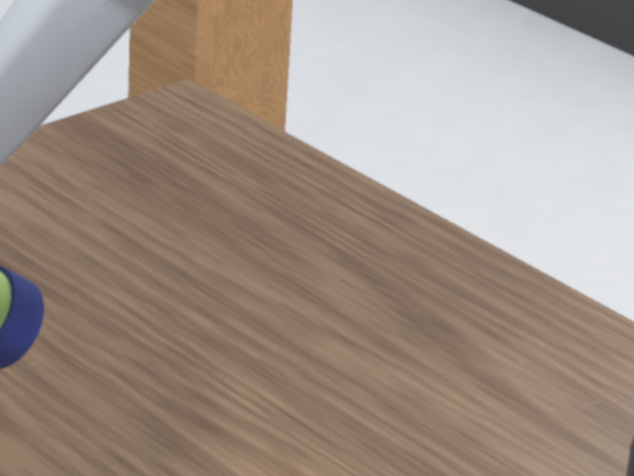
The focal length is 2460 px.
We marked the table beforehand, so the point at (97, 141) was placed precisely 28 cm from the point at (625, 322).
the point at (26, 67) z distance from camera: 58.1 cm
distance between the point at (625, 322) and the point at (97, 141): 28 cm
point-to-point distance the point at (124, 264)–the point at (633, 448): 26.5 cm
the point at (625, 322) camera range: 106 cm
